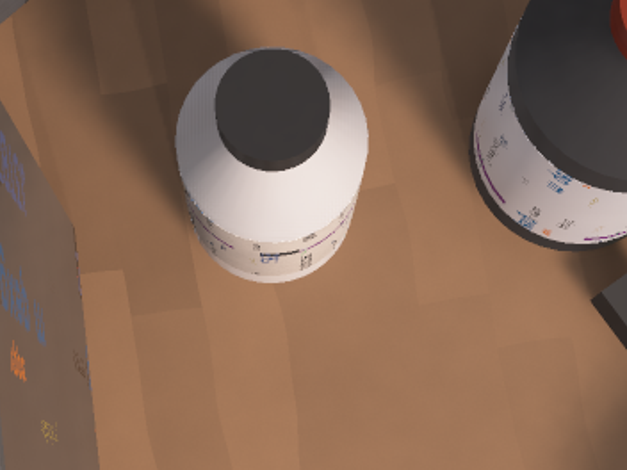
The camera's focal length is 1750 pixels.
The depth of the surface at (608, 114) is 45.6 cm.
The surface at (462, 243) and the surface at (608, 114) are 12.9 cm apart.
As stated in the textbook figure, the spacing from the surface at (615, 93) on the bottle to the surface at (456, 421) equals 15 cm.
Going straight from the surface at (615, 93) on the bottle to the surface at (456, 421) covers 15 cm.
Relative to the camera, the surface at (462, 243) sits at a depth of 56.3 cm.
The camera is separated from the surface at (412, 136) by 56.9 cm.
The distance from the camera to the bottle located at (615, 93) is 44 cm.
